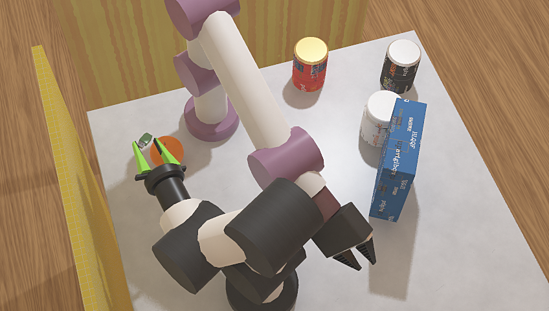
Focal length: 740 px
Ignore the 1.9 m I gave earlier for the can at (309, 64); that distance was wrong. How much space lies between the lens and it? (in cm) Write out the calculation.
True size ~ 7.2 cm
Edge pixels: (293, 62), (326, 66)
Size in the image = sqrt((326 - 293)**2 + (66 - 62)**2) = 33 px
Depth = focal length * true size / size in the image = 740 * 7.2 / 33 = 161.5 cm
